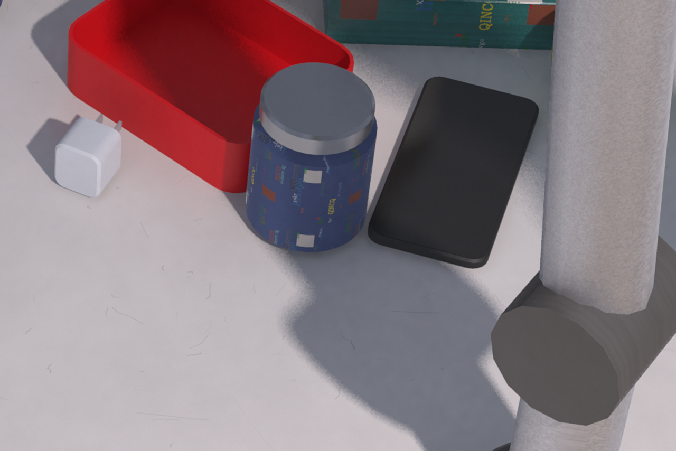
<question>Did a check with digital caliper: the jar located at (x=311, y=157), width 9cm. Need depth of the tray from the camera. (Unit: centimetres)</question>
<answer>223</answer>
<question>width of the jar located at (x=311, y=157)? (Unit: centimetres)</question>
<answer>9</answer>
